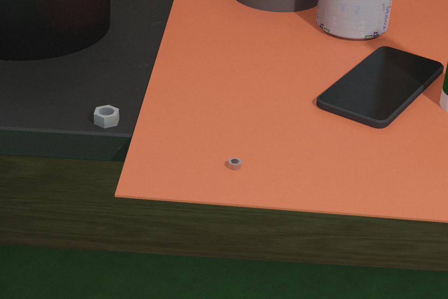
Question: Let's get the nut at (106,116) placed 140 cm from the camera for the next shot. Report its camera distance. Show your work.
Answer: True size ≈ 2.0 cm
Edge pixels: (94, 117), (118, 115)
Apparent size = sqrt((118 - 94)^2 + (117 - 115)^2) = 24 px
Focal length ≈ 880 px
Depth = focal length * true size / apparent size = 880 * 2.0 / 24 = 73.3 cm
